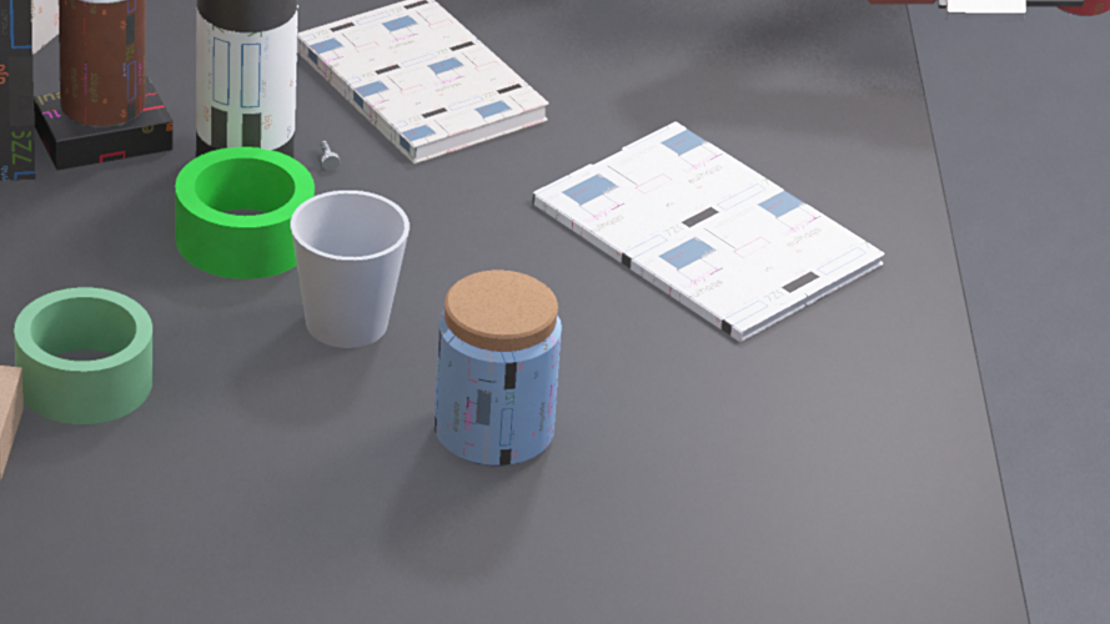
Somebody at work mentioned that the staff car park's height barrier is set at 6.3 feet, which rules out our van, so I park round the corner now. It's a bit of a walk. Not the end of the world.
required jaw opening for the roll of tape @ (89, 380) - 0.3 feet
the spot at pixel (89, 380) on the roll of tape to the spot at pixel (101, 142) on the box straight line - 1.1 feet
